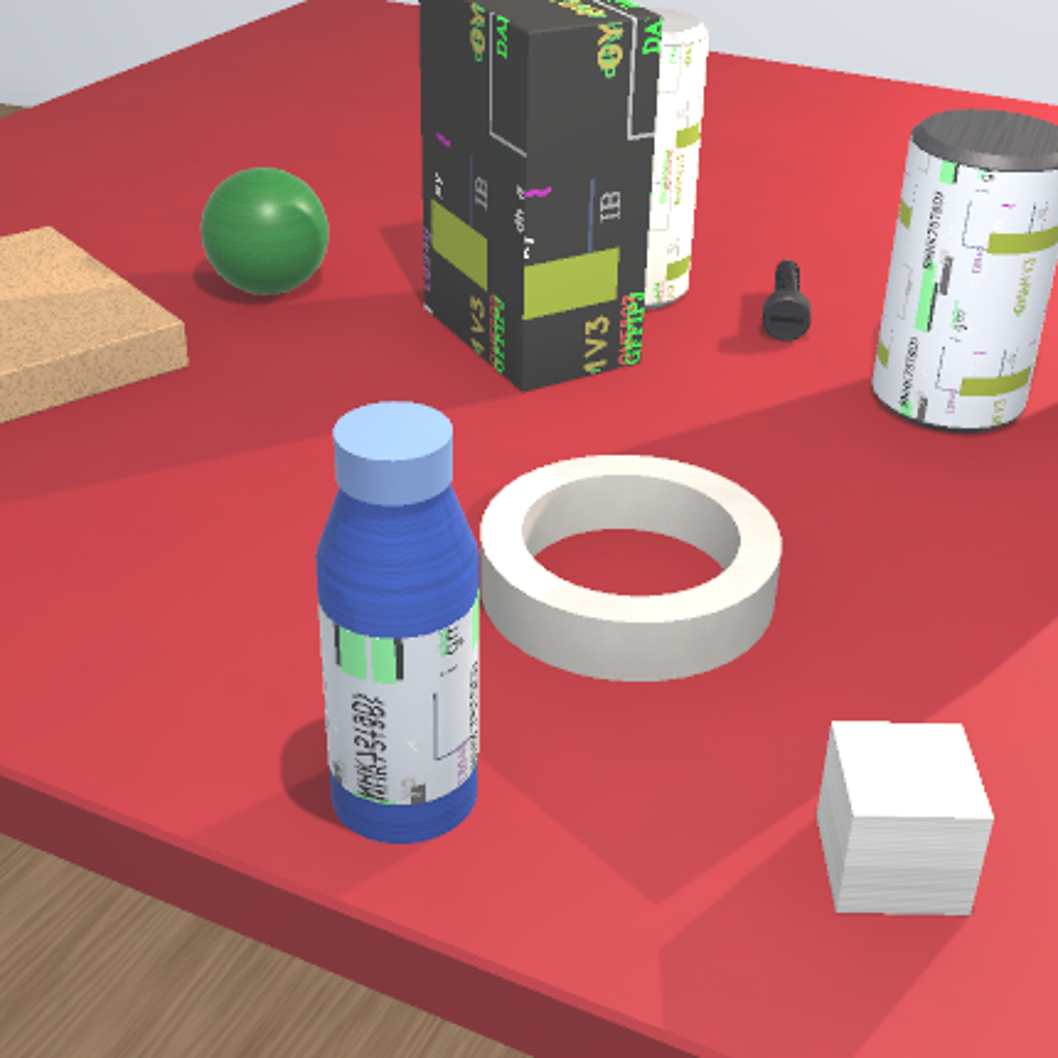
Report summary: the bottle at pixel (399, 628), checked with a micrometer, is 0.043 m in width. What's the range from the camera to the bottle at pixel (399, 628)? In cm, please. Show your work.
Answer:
Real size ~ 4.3 cm (your figure)
Edge pixels: (321, 622), (476, 622)
Size in the image = 476 - 321 = 155 px
Focal length ~ 1500 px
Distance = focal length * real size / size in the image = 1500 * 4.3 / 155 = 41.6 cm
